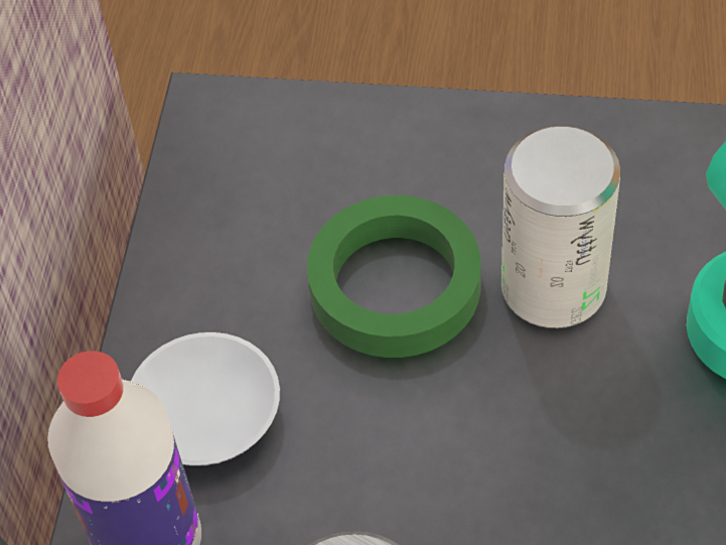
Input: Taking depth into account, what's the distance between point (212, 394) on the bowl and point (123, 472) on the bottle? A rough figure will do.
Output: about 0.17 m
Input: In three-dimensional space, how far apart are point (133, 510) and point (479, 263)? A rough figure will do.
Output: about 0.28 m
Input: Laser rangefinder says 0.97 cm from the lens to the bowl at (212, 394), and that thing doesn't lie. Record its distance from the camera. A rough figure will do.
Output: Roughly 0.97 m. The 0.97 cm figure must have the wrong number or unit.
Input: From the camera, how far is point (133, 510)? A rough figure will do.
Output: about 0.83 m
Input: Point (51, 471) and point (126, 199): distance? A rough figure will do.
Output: about 0.23 m
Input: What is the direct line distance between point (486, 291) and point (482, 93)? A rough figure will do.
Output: about 0.17 m
